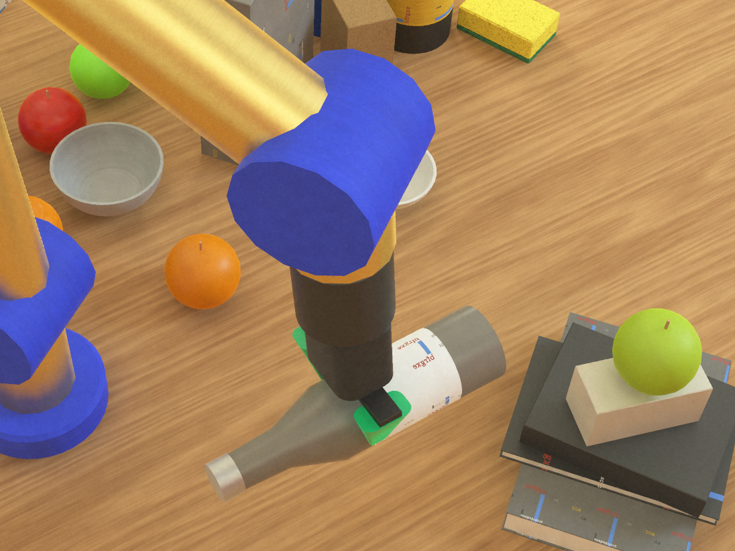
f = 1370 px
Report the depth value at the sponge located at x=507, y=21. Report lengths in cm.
148.8
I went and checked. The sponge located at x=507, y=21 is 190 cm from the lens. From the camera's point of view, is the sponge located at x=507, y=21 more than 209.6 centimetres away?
No
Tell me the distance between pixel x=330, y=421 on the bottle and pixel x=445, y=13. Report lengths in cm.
81.7
